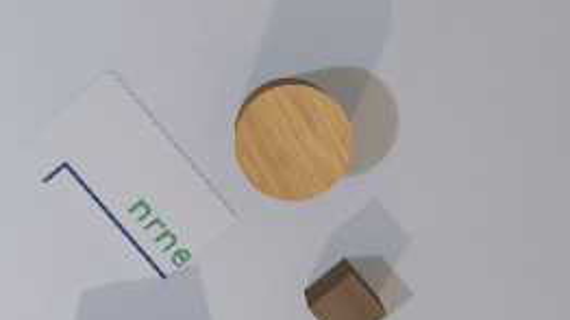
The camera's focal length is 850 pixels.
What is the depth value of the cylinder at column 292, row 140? 334 millimeters.
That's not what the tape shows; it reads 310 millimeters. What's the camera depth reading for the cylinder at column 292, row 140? 310 millimeters.
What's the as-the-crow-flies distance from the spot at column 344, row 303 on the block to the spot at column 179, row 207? 77 millimeters.
